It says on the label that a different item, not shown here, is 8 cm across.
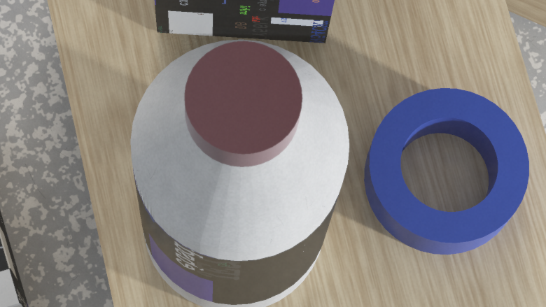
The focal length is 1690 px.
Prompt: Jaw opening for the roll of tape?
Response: roughly 5.2 cm

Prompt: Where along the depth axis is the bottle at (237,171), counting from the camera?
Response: roughly 44.1 cm

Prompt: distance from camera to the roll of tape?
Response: roughly 56.1 cm

